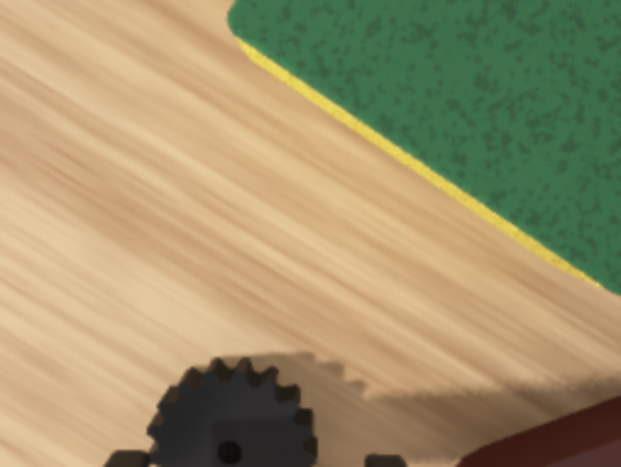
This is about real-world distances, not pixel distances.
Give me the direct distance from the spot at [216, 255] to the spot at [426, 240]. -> 56 mm.
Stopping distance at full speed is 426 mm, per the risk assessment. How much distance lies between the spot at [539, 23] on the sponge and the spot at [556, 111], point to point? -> 16 mm.
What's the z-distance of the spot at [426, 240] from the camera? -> 162 mm.
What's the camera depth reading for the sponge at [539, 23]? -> 119 mm.
